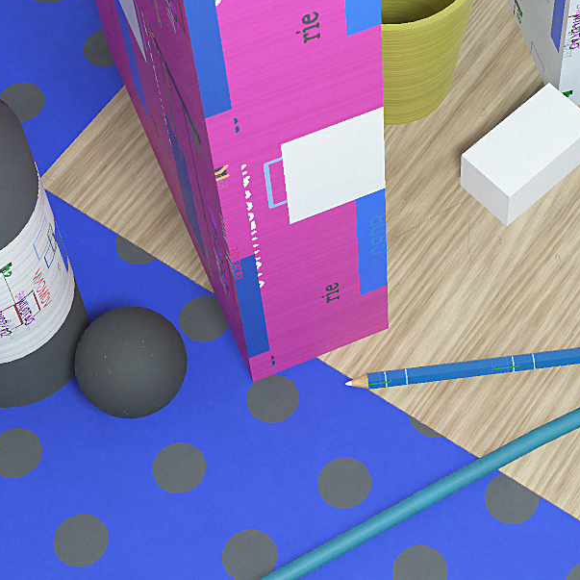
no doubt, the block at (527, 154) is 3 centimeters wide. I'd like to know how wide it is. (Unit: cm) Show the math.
Real size = 3.0 cm, as given
Answer: 3.0 cm
